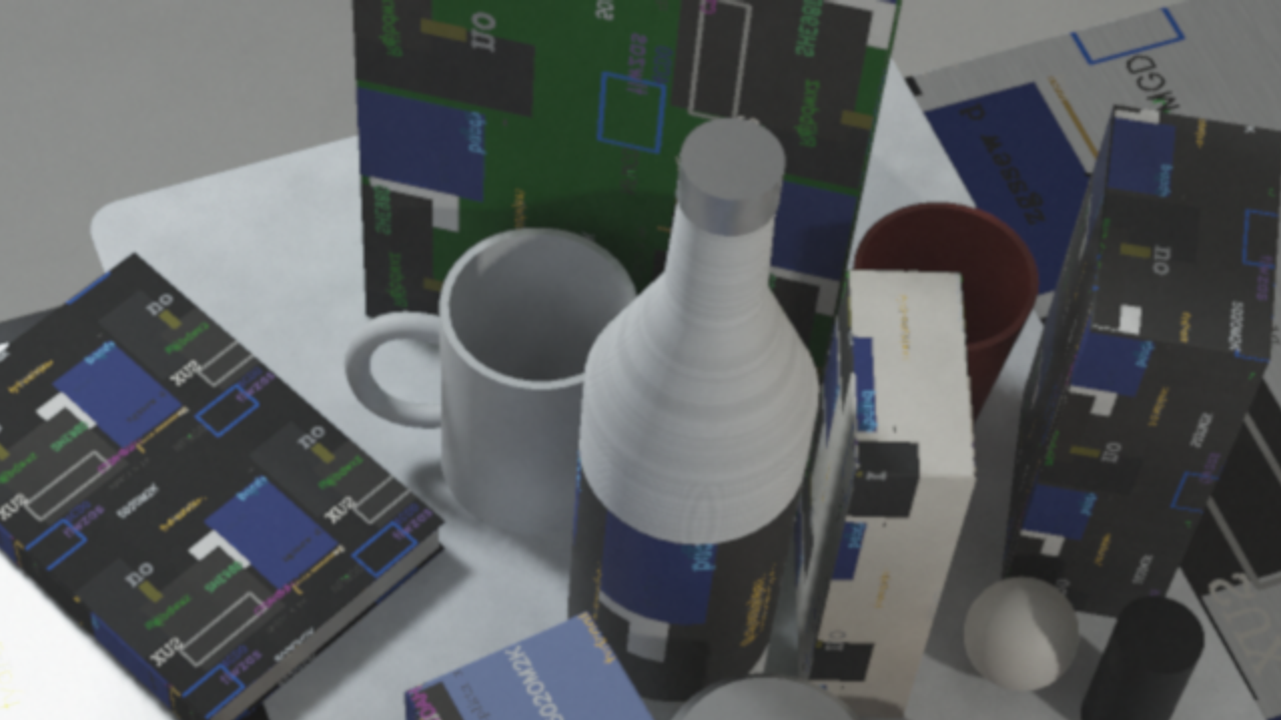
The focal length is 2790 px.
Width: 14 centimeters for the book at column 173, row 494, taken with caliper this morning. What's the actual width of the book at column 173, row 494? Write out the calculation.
Actual size ≈ 14.0 cm, as given
So the width is 14.0 cm.
